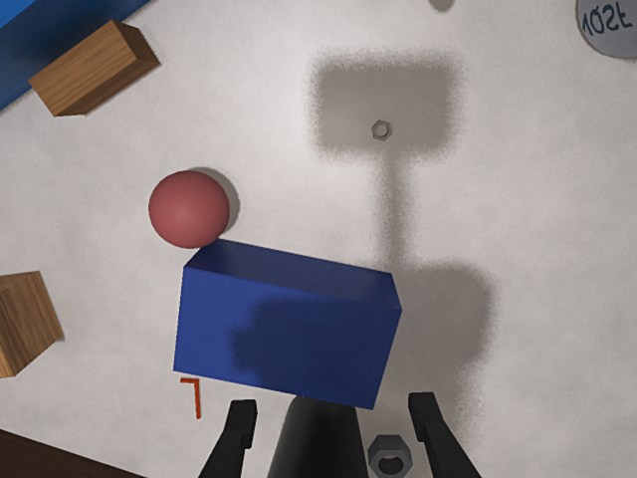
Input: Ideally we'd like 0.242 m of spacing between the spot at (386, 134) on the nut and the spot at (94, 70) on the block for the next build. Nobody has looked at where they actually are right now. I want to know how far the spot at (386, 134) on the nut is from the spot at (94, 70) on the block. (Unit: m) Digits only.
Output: 0.146
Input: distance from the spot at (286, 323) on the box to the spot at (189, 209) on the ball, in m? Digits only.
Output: 0.074
